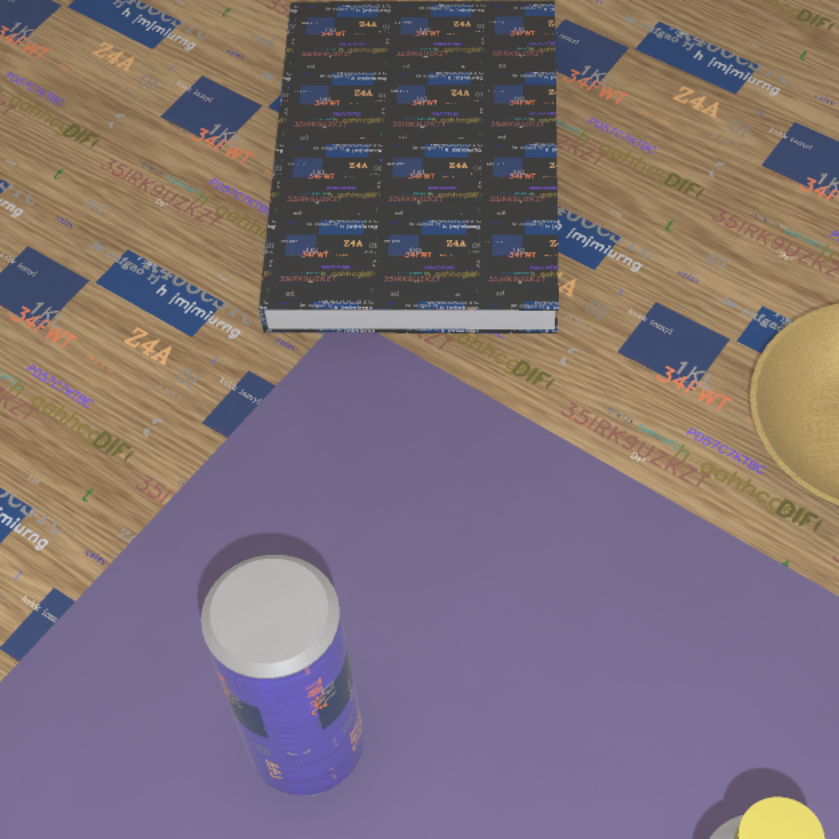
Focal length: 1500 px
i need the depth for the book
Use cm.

81.9 centimetres or so.

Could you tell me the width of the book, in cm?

I'd put it at 15.5 centimetres.

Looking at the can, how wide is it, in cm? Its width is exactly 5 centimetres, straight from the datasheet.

That's given as 5 centimetres.

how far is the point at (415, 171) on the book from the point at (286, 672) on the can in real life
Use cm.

I get 37 centimetres.

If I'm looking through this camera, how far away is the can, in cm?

Depth: 55.3 centimetres.

